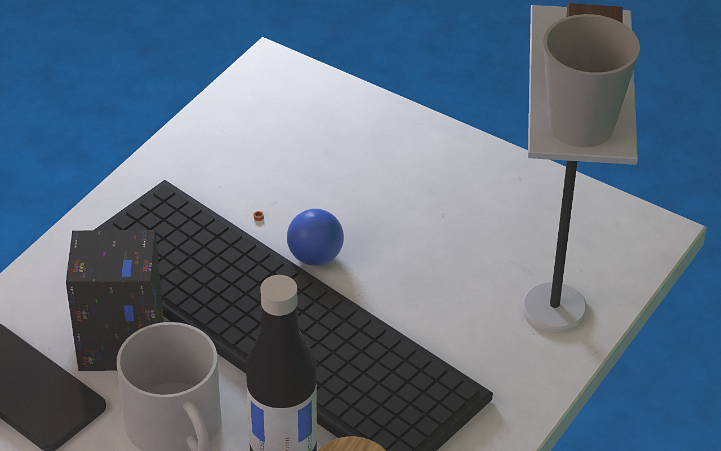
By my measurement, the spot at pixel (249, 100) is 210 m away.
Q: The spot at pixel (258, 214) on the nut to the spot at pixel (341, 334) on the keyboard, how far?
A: 20 cm.
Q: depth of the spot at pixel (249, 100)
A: It looks closer to 206 cm, so I'd double-check that 210 m.
